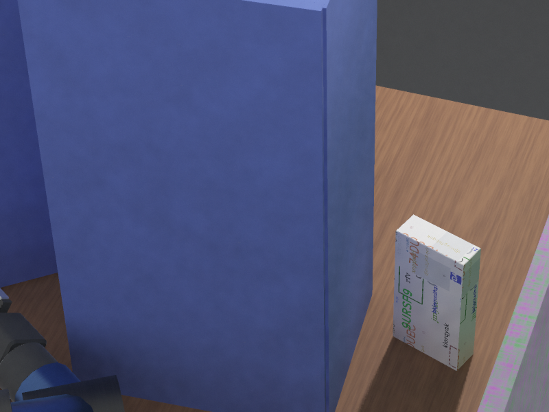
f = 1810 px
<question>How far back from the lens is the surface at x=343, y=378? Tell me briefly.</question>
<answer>Roughly 215 centimetres.</answer>
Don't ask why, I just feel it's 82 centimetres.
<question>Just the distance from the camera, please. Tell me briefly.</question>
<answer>About 215 centimetres from the camera.</answer>
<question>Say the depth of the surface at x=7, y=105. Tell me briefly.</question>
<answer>About 211 centimetres from the camera.</answer>
